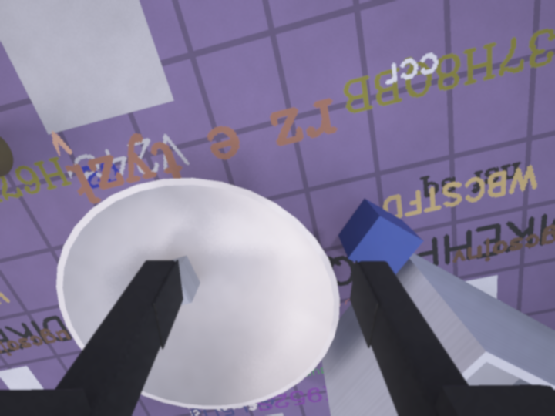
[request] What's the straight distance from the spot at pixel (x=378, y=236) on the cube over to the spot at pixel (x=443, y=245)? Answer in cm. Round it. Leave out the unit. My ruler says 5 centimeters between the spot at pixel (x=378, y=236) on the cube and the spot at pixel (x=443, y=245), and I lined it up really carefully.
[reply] 5
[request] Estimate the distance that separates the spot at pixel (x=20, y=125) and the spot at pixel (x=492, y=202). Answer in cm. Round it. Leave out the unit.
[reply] 22
